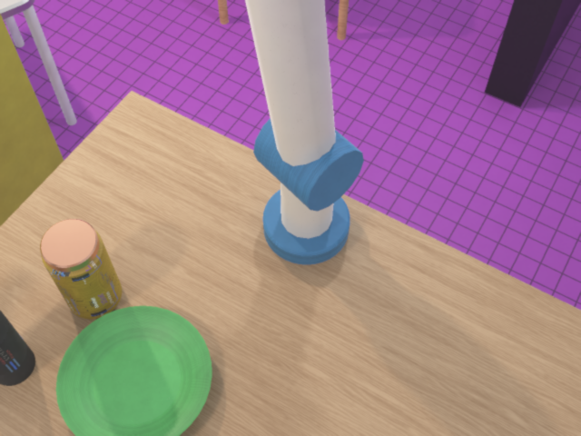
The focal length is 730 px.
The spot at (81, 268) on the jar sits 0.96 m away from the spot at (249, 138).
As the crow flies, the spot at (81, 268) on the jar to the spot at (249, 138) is 0.96 m.
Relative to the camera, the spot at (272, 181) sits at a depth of 0.933 m.
